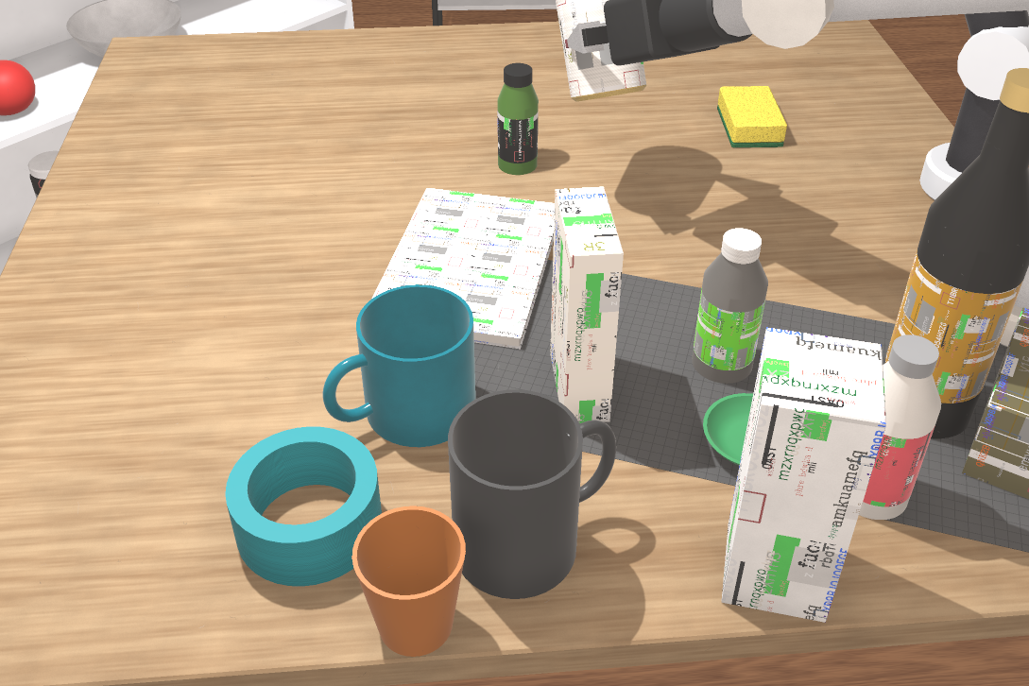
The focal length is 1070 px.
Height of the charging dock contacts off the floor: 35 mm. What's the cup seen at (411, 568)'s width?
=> 70 mm
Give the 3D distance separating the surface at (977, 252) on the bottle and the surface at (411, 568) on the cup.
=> 447 mm
